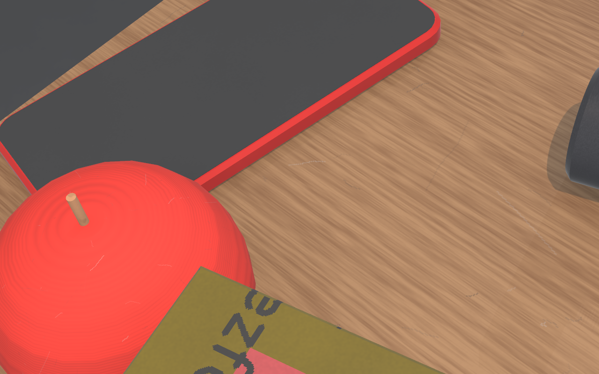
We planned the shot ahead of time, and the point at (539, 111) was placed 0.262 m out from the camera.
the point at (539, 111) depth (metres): 0.262
